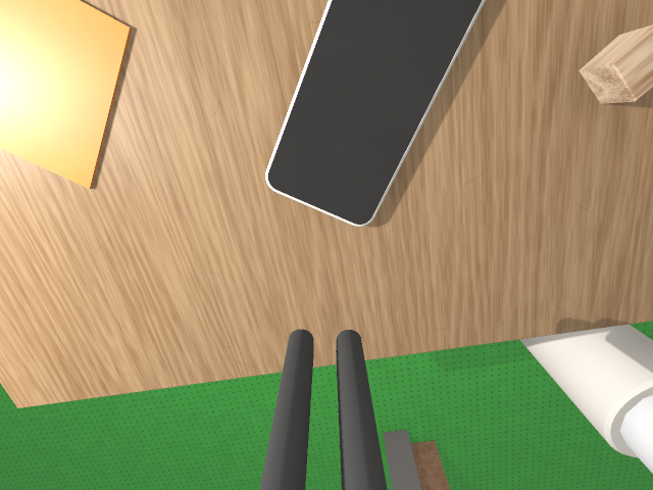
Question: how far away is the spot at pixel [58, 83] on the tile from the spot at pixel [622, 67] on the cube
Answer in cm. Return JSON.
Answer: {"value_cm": 32}

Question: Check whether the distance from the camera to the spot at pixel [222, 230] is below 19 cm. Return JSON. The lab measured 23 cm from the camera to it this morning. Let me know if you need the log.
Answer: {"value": false}

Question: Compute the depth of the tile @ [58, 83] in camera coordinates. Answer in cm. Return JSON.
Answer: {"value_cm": 20}

